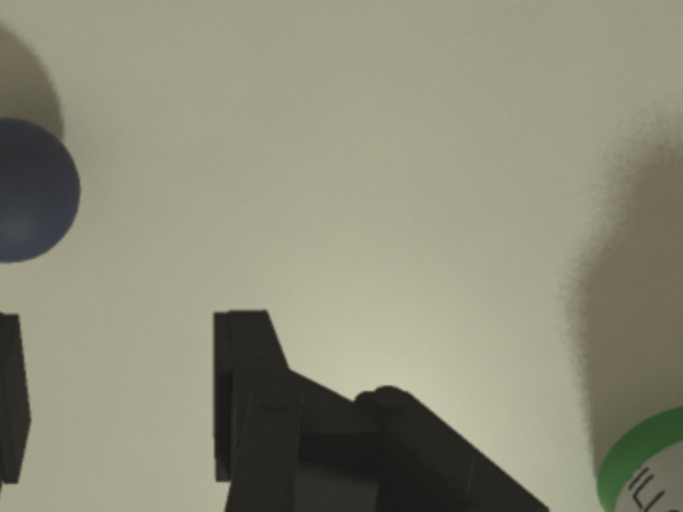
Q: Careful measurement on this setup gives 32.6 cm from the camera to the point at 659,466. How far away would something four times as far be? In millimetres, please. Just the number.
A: 1304
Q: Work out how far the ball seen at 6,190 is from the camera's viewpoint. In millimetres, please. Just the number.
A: 226
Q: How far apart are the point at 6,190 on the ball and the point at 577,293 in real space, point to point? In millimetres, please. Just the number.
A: 182
